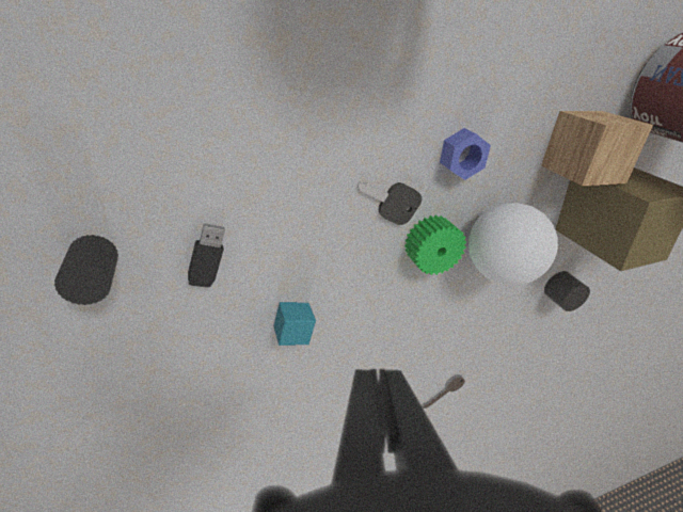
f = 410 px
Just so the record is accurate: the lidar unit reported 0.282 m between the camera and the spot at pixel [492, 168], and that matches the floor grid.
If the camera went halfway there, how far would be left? 0.141 m
